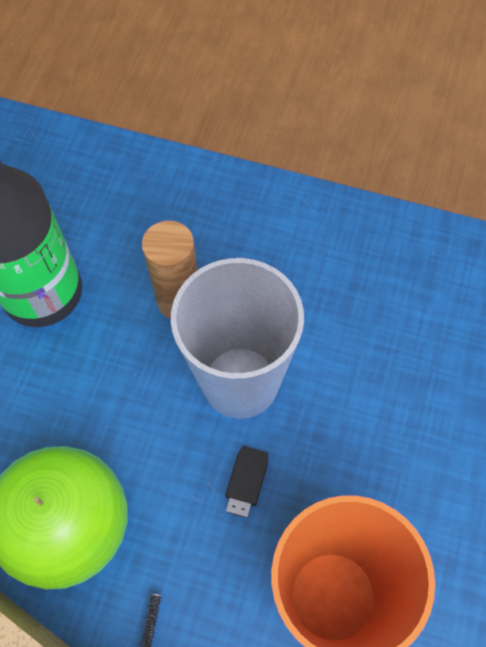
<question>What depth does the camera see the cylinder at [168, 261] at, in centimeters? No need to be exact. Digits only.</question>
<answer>48</answer>
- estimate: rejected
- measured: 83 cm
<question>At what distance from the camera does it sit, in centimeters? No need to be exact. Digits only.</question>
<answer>83</answer>
